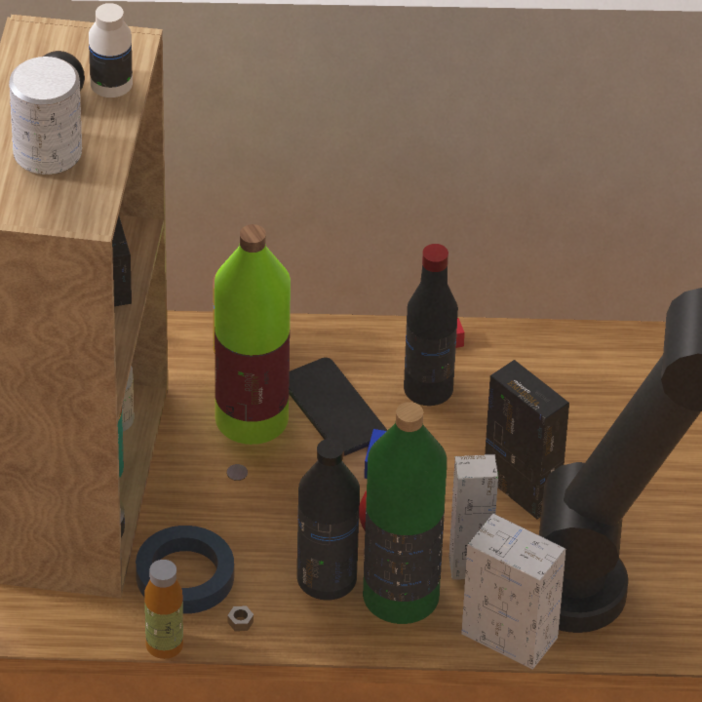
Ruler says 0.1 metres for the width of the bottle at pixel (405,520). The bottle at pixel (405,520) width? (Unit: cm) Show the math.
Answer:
Physical span ≈ 10.0 cm (given)
Answer: 10.0 cm
